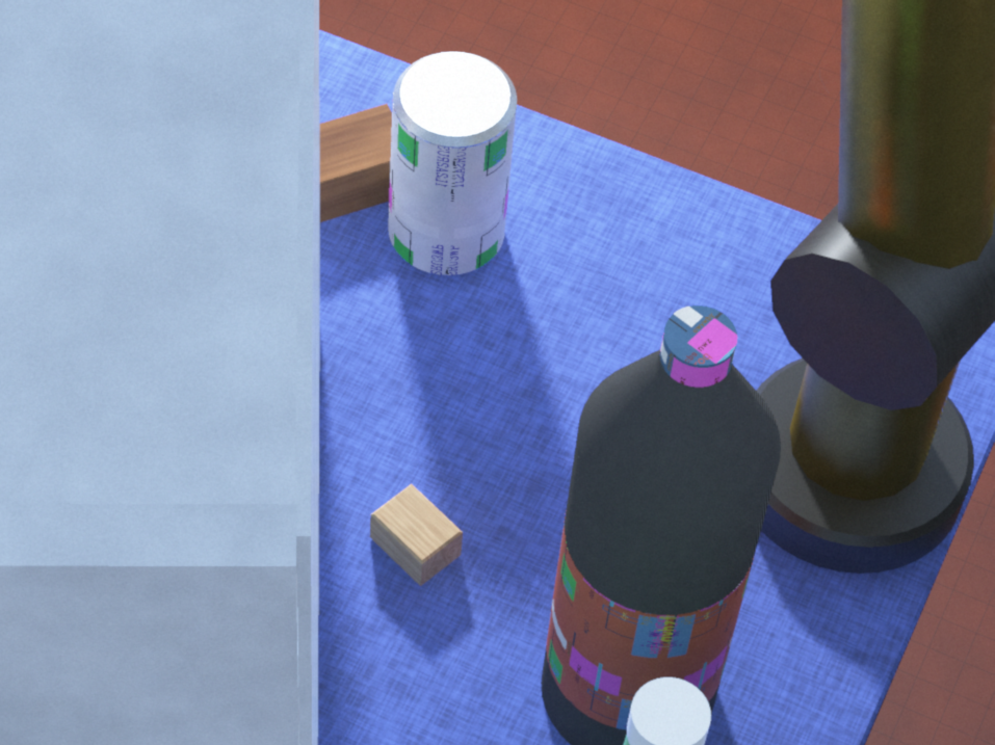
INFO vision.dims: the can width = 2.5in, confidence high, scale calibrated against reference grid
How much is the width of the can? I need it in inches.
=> I'll go with the given 2.5in.
